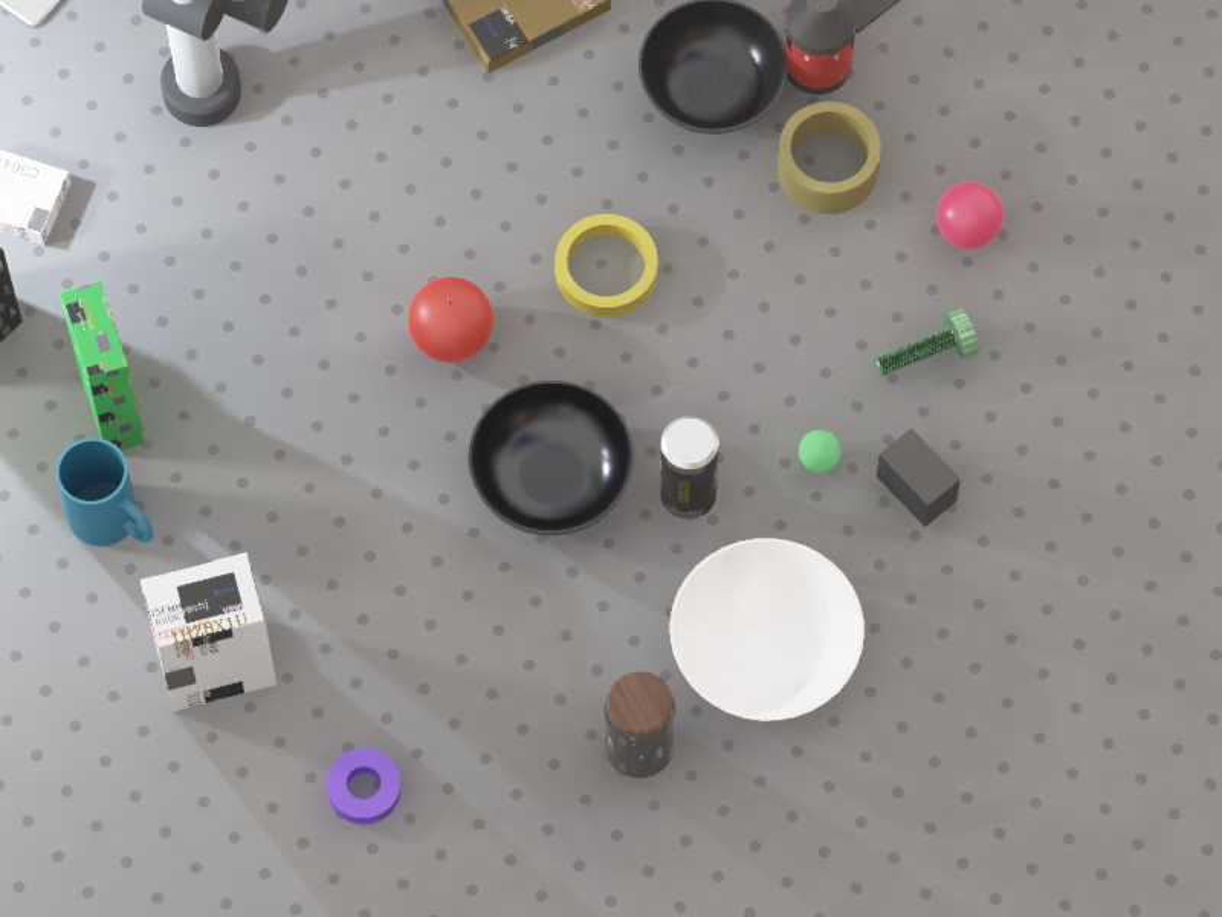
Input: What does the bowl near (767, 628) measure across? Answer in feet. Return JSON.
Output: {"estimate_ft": 0.6}
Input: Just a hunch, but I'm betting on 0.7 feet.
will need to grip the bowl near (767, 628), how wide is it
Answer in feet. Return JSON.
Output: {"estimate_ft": 0.6}
